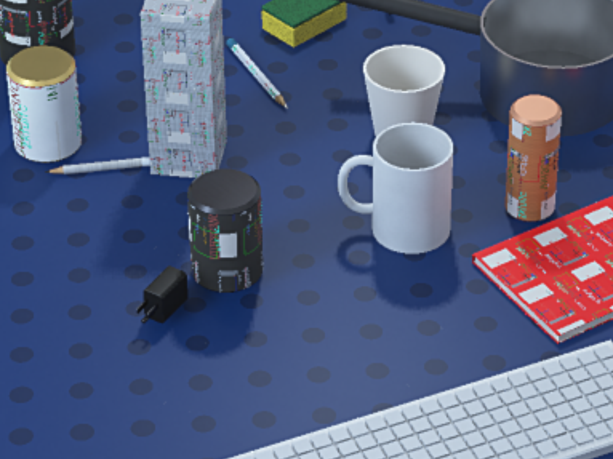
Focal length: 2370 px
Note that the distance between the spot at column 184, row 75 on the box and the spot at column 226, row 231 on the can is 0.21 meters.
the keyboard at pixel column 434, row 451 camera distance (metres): 2.25
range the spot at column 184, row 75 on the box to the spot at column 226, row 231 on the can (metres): 0.21
